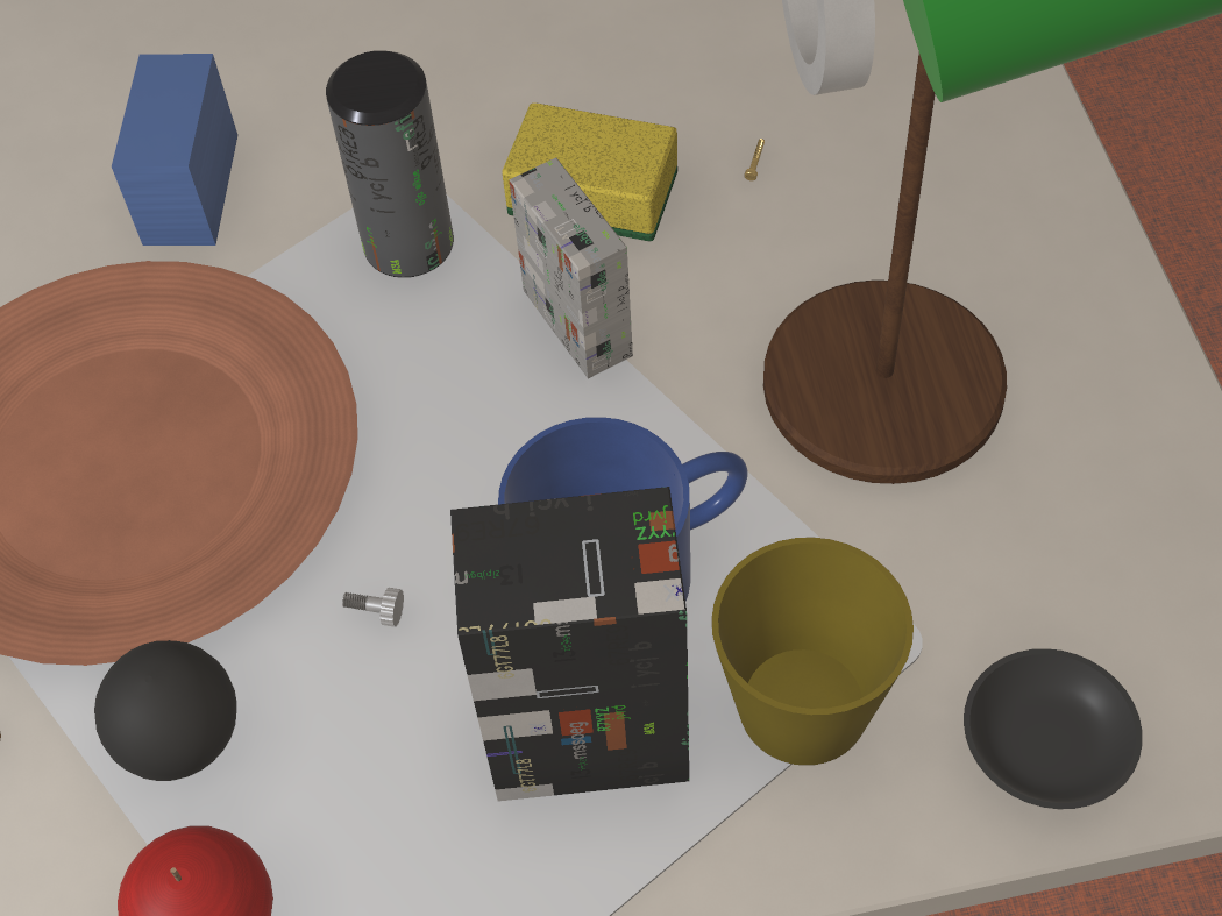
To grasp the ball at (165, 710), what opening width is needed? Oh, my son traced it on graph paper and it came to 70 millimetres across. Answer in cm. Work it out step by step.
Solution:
True size = 7.0 cm (your figure)
So the width is 7.0 cm.
